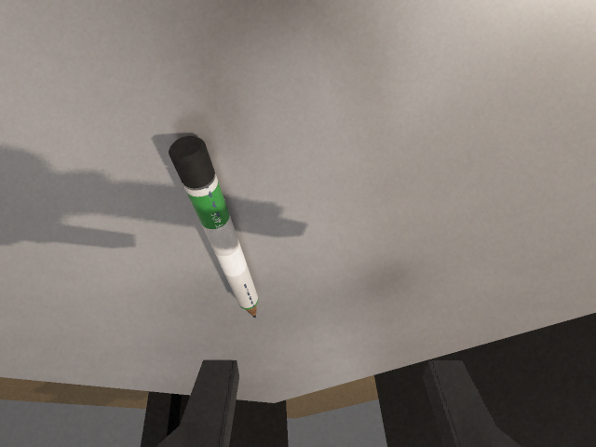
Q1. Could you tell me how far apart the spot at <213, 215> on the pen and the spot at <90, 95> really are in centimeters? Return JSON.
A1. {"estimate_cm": 4.9}

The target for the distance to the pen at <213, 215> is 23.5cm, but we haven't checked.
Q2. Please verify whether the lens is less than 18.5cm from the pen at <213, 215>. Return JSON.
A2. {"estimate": true}

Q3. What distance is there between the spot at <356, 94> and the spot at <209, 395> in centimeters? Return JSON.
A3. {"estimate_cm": 9.6}

